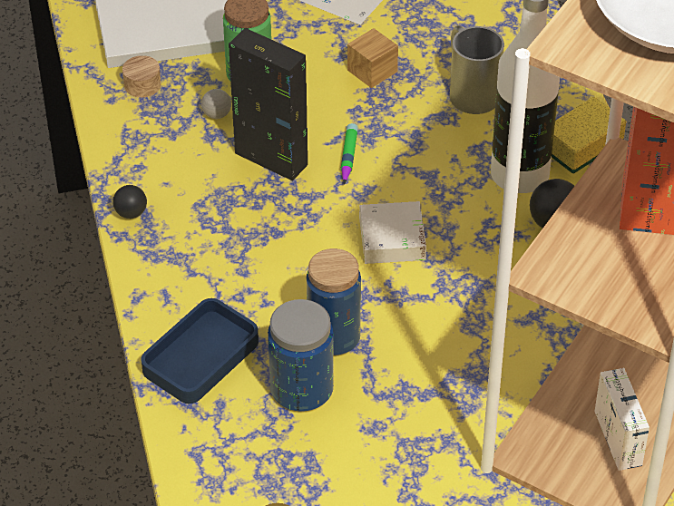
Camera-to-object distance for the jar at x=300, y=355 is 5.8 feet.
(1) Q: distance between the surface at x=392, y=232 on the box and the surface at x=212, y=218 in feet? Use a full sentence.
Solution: Measured point to point, the surface at x=392, y=232 on the box and the surface at x=212, y=218 are 0.6 feet apart.
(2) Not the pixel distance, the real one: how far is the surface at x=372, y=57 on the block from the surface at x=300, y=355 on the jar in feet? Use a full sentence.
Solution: The Euclidean distance from the surface at x=372, y=57 on the block to the surface at x=300, y=355 on the jar measures 1.5 feet.
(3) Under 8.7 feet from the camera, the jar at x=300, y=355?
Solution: yep
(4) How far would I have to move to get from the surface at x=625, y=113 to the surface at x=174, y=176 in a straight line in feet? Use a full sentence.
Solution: The vector from the surface at x=625, y=113 to the surface at x=174, y=176 has a length of 4.2 feet.
